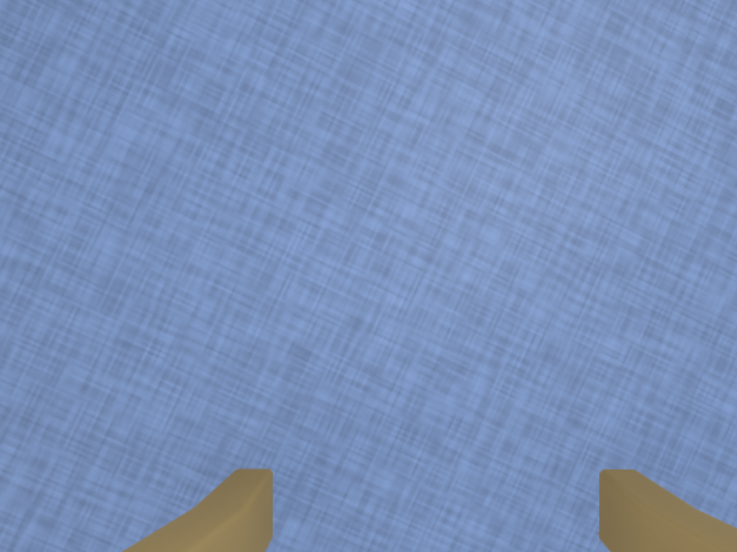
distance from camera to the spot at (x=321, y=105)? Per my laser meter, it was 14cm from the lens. 14cm
